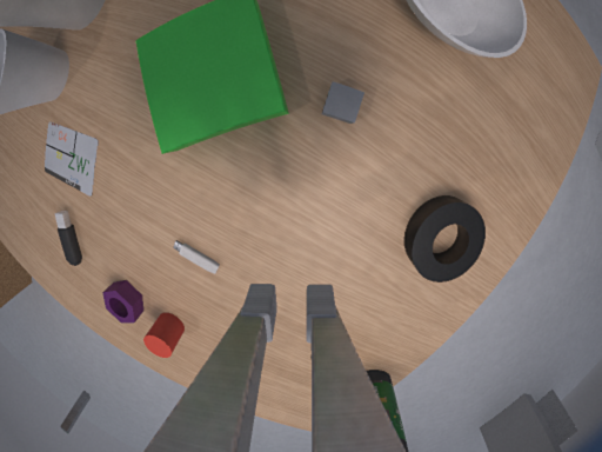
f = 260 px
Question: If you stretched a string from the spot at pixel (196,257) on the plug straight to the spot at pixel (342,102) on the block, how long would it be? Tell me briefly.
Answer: Straight line: 153 mm.

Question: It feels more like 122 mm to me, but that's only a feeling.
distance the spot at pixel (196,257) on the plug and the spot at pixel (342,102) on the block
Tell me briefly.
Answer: That's roughly 153 mm.

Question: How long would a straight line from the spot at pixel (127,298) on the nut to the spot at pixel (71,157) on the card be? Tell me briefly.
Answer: roughly 145 mm

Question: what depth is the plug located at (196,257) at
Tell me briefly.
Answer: Maybe 192 mm.

